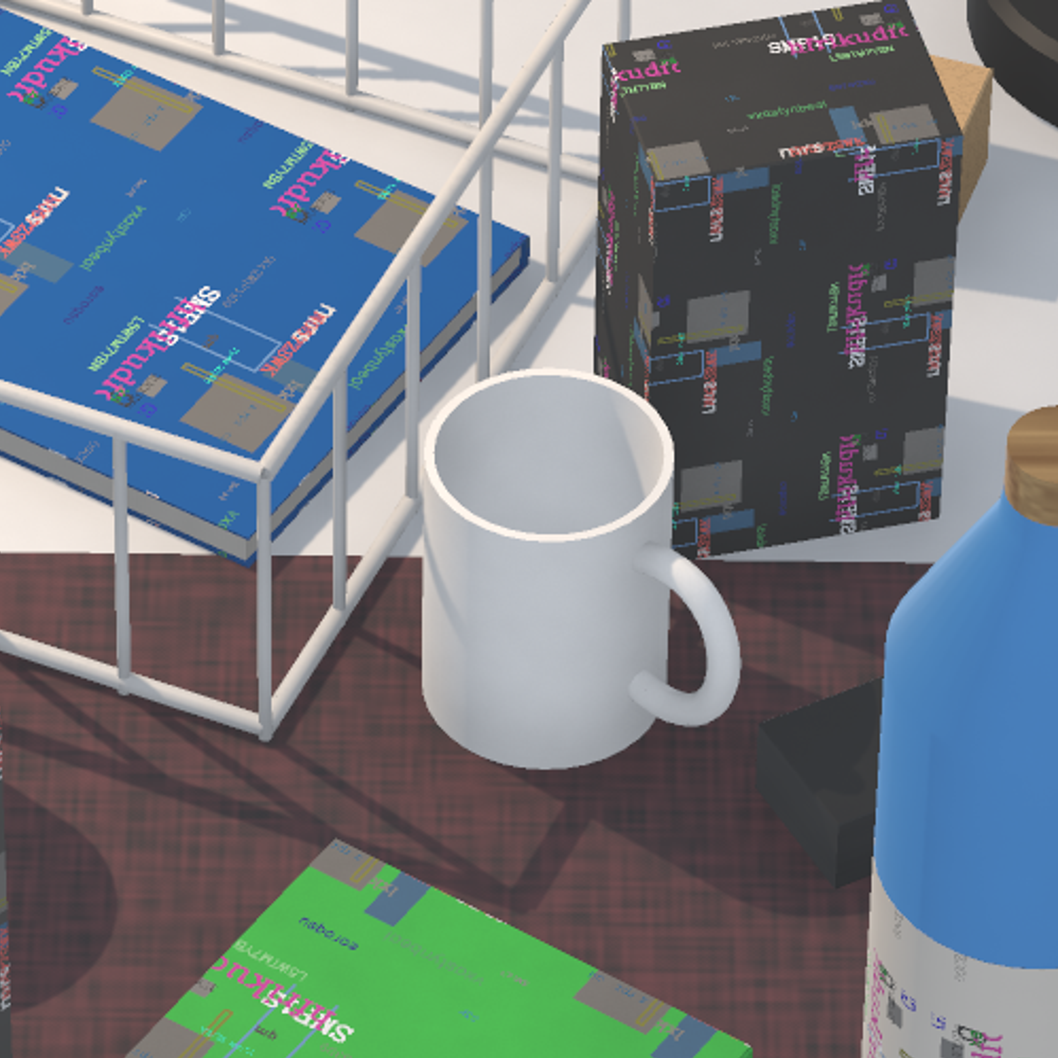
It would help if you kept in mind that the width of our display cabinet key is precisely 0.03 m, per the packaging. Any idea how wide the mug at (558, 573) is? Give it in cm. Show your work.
Depth ≈ 288.5 cm
Edge pixels: (422, 609), (671, 526)
Apparent size = sqrt((671 - 422)^2 + (609 - 526)^2) = 262 px
Focal length ≈ 9730 px
True size = depth * apparent size / focal length = 288.5 * 262 / 9730 = 7.8 cm
